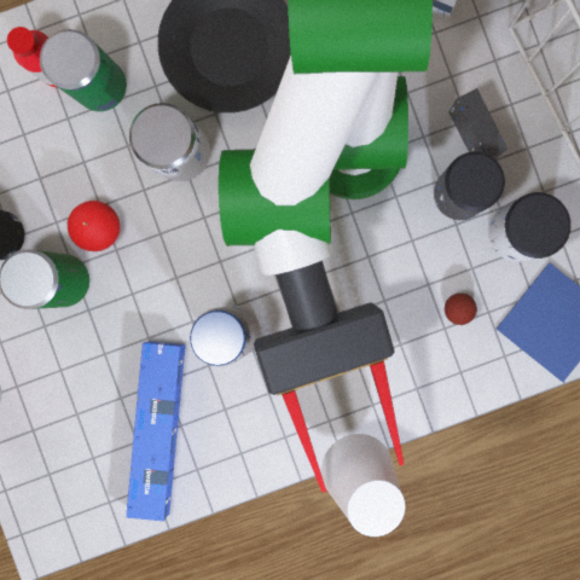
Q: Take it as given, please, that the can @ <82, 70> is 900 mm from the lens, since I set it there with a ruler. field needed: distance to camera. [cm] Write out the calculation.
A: Distance from the camera = 90.0 cm (from the question)
So the depth is 90.0 cm.
